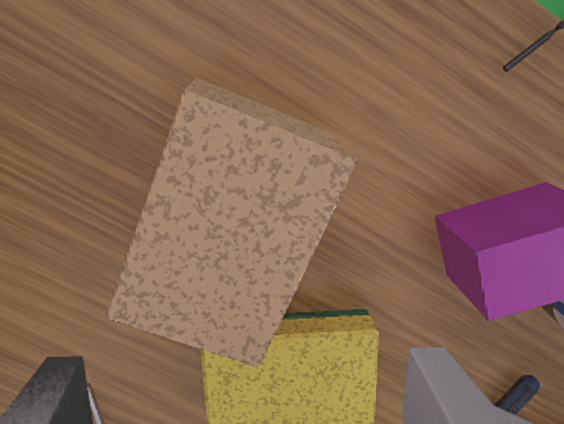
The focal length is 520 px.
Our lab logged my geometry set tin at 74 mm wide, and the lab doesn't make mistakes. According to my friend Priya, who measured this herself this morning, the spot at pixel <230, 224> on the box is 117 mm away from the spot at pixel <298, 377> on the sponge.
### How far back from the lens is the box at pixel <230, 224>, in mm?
208 mm.

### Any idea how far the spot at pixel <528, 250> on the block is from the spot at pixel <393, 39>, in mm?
116 mm.

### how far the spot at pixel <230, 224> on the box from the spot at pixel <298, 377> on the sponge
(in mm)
117 mm.

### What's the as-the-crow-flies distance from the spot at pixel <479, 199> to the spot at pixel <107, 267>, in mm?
204 mm.

